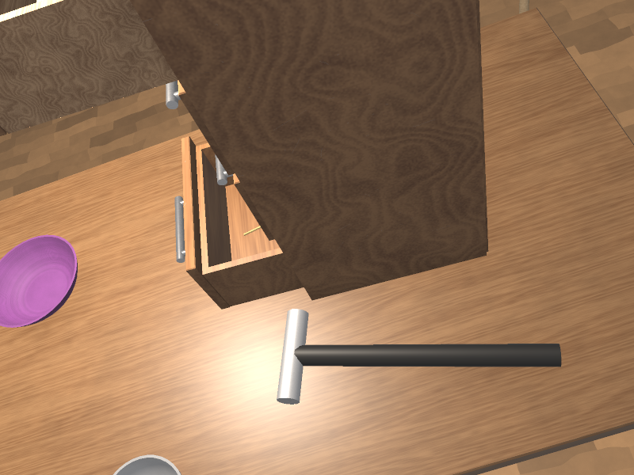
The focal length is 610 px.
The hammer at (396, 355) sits 27.1in from the camera.
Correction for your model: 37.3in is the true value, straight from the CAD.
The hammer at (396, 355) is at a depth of 37.3in.
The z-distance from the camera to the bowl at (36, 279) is 49.3in.
